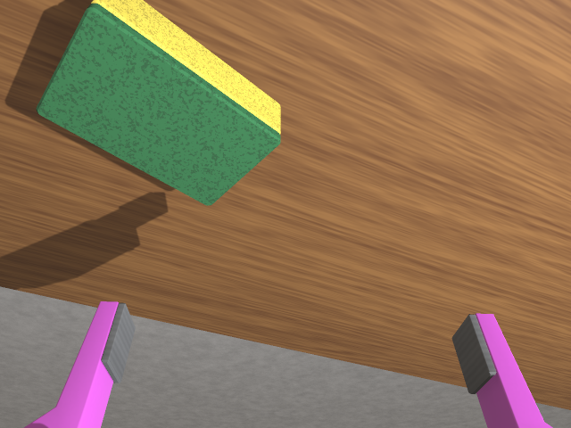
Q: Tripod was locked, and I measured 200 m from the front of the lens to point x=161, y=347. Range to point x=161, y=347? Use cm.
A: That 200 m doesn't fit this picture. I'd estimate 199.3 centimeters.
